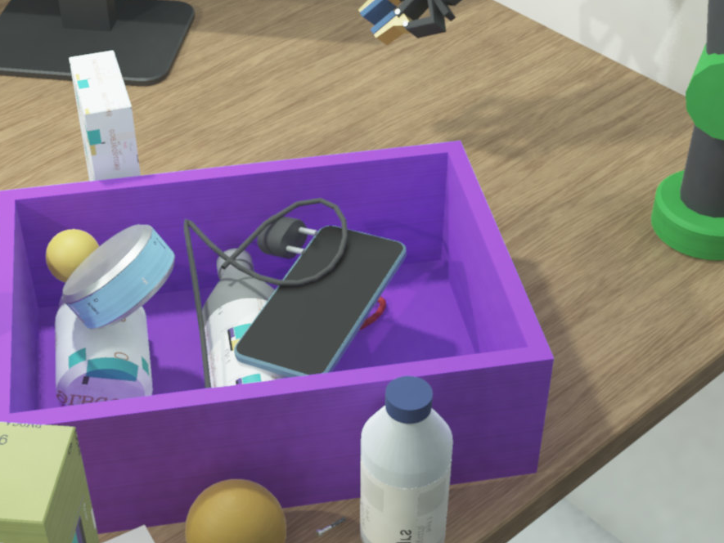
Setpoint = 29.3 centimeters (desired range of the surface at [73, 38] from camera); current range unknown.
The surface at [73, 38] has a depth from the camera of 139.9 centimeters.
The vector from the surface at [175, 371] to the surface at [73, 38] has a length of 53.3 centimeters.
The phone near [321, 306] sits 96.1 centimeters from the camera.
